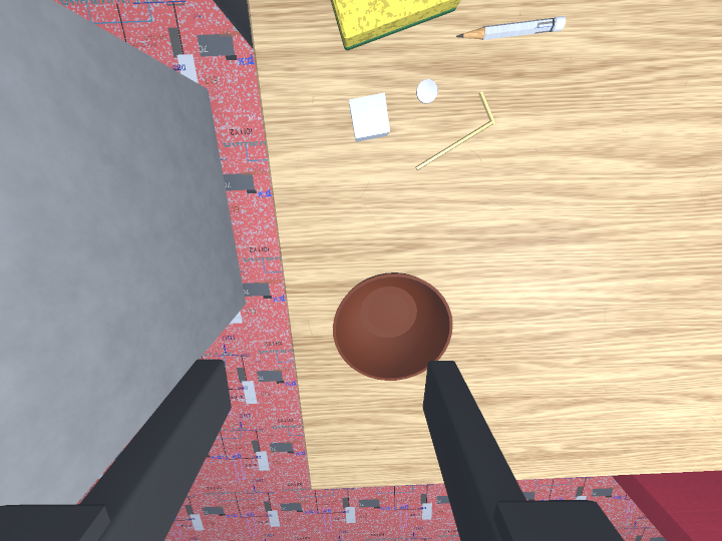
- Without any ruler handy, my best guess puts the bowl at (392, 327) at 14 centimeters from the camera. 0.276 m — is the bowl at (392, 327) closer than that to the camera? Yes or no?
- no
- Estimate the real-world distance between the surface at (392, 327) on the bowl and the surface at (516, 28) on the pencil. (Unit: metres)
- 0.296 m
